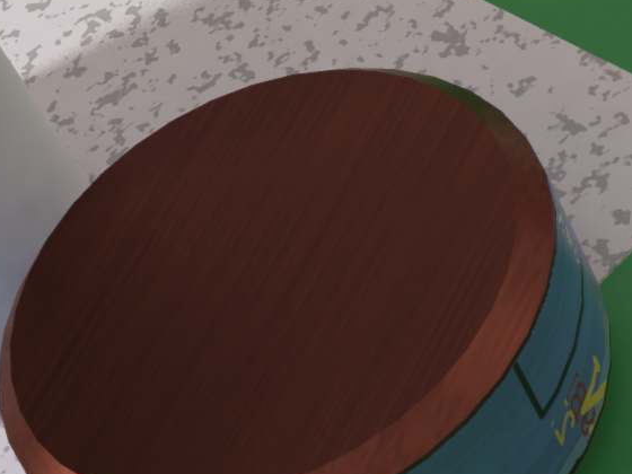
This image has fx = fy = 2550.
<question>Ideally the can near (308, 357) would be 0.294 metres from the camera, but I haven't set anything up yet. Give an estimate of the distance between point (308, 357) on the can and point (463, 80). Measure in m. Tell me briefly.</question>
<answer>Around 0.091 m.</answer>
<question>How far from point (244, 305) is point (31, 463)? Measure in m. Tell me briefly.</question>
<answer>The distance is about 0.037 m.</answer>
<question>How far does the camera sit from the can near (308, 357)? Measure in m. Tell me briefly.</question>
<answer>About 0.343 m.</answer>
